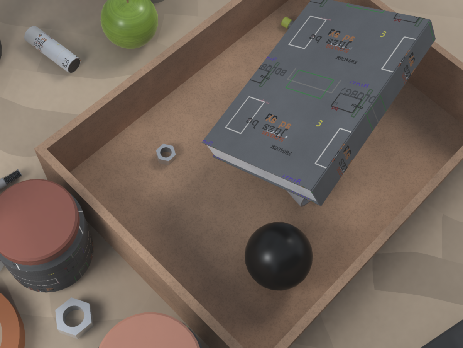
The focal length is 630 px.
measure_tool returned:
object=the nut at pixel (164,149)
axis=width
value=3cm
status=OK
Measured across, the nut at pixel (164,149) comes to 3cm.
